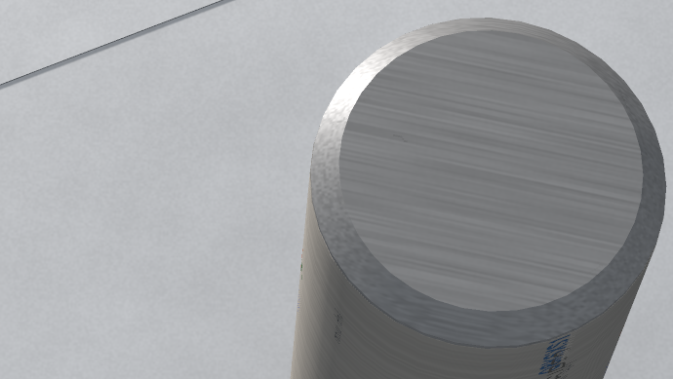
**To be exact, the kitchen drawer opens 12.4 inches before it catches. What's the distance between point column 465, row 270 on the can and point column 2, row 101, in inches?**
7

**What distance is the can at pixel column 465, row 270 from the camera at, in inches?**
17.5

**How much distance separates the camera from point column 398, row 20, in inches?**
23.9

